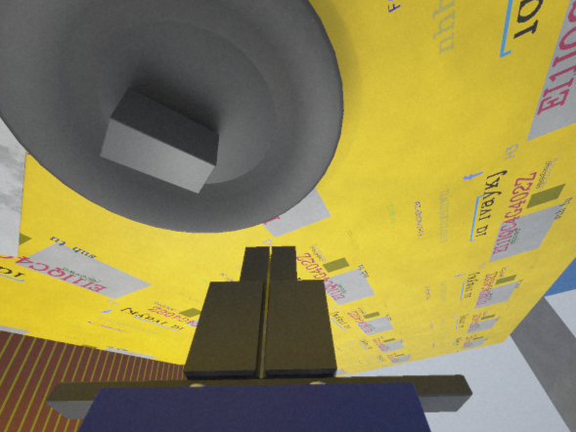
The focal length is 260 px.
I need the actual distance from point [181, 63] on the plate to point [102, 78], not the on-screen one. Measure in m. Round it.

0.05 metres

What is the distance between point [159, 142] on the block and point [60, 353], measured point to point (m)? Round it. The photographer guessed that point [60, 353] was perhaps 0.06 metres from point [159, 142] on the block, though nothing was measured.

0.86 metres

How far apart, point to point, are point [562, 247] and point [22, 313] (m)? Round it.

0.82 metres

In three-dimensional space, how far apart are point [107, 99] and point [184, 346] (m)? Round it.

0.55 metres

